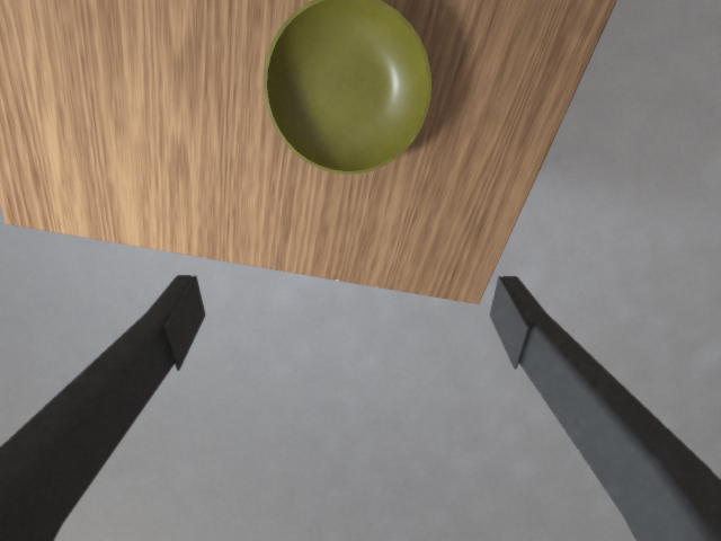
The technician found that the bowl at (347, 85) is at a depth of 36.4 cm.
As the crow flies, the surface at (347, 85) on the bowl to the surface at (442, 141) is 10.4 cm.
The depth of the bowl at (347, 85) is 36.4 cm.
